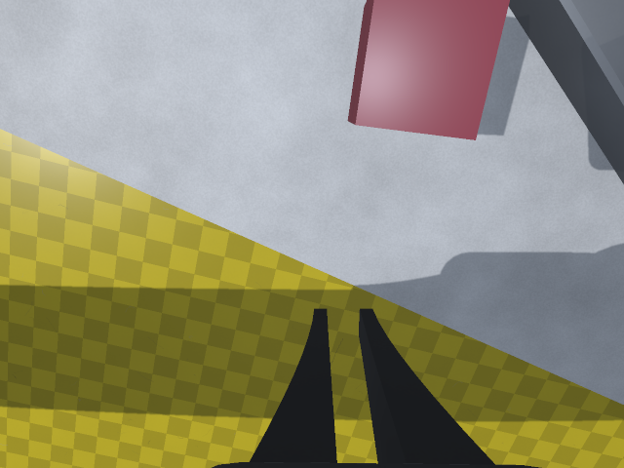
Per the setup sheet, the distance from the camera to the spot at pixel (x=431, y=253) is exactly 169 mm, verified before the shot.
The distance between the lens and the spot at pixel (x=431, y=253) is 169 mm.
